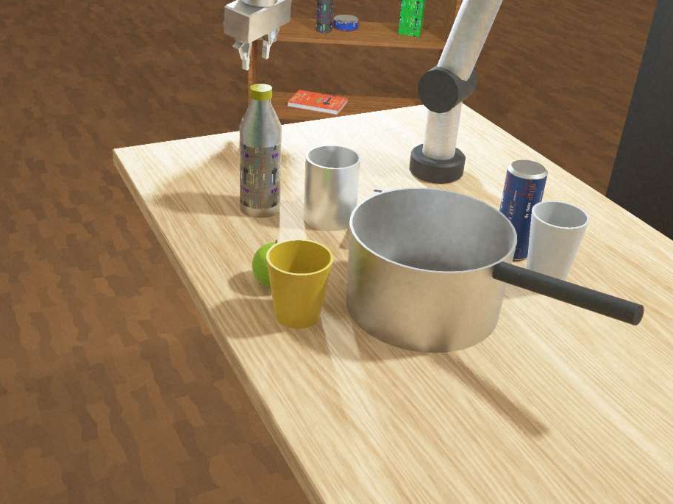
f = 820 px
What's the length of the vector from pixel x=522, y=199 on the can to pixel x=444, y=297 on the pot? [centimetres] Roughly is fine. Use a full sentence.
The direct distance between pixel x=522, y=199 on the can and pixel x=444, y=297 on the pot works out to 25 cm.
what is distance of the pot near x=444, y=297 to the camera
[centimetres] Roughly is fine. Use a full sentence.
The camera sees the pot near x=444, y=297 at a depth of 92 cm.
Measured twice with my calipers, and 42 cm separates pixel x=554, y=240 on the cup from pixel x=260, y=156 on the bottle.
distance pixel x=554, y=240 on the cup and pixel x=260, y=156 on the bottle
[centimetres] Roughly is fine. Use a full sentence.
Measured point to point, pixel x=554, y=240 on the cup and pixel x=260, y=156 on the bottle are 42 cm apart.
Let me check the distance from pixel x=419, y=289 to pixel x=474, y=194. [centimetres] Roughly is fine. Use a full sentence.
A straight line from pixel x=419, y=289 to pixel x=474, y=194 would be 44 cm long.
